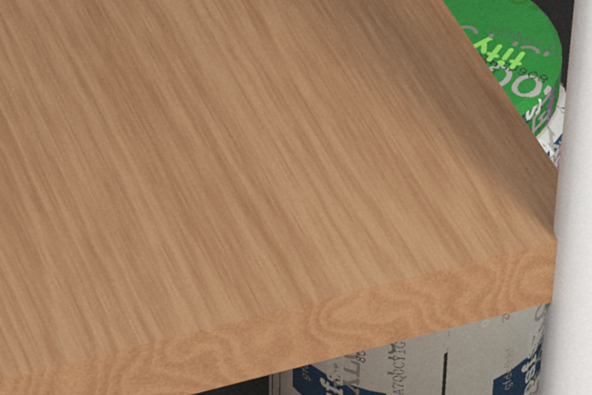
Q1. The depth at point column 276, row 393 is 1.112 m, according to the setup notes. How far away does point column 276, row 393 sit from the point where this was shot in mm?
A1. It's 1112 millimetres, as stated.

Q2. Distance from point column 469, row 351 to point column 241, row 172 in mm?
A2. I get 407 millimetres.

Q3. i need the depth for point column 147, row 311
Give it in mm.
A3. Depth: 622 millimetres.

